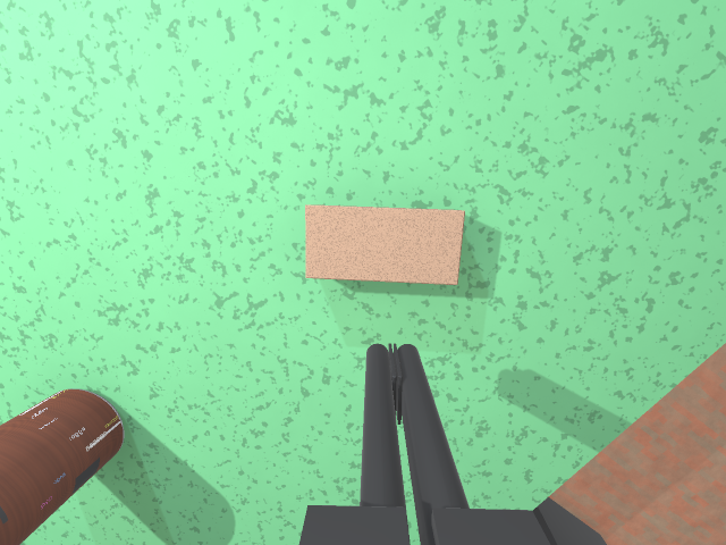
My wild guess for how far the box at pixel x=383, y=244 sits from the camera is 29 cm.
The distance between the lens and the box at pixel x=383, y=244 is 20.1 cm.
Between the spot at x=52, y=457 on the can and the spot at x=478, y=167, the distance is 35.7 cm.
